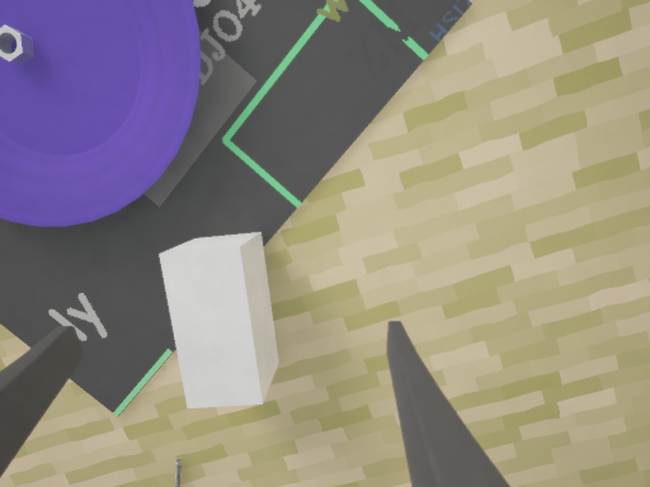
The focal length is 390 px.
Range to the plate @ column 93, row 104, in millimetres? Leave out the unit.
222

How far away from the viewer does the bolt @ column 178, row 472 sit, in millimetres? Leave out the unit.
266

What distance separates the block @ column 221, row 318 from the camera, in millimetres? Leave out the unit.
196

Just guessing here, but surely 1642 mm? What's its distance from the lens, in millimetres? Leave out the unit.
196

